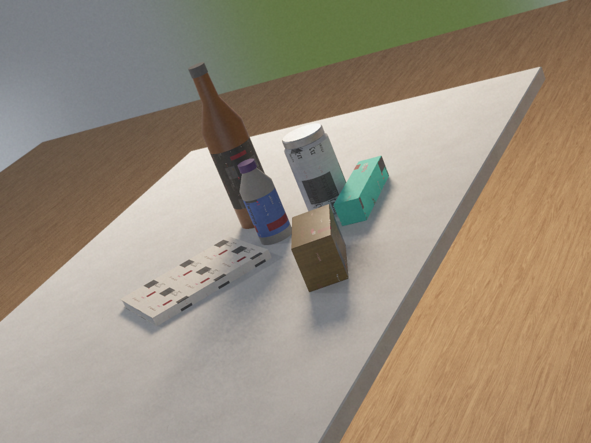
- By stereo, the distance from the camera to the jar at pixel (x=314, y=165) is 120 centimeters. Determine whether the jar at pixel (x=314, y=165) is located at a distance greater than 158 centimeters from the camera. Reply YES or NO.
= NO
